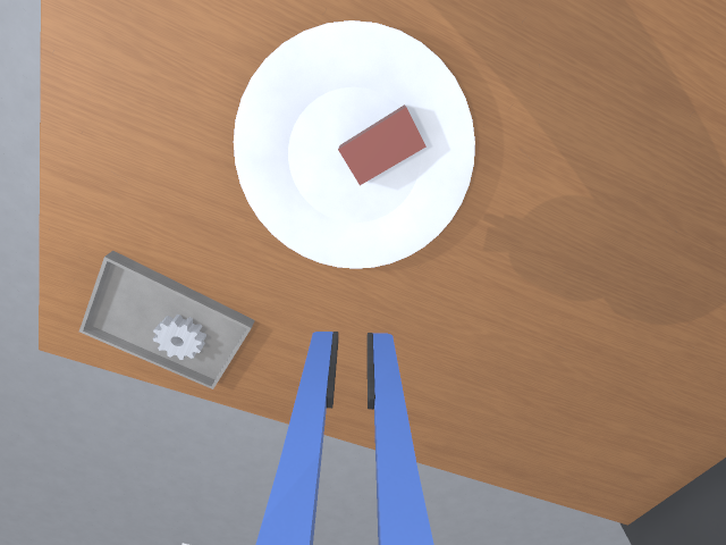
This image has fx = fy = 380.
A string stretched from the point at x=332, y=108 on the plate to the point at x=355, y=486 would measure 1.844 meters.
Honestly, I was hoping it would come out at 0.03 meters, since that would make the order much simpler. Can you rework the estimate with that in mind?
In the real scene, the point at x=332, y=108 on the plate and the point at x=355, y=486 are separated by 1.844 meters, point to point.
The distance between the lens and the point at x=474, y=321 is 0.432 meters.
